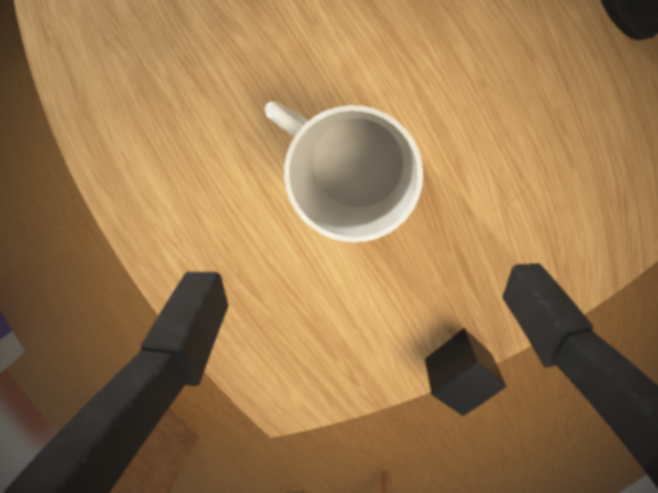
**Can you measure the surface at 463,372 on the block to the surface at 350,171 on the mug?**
0.209 meters

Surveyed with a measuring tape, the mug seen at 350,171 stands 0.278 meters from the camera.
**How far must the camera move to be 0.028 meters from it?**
0.25 meters

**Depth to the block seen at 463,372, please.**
0.273 meters

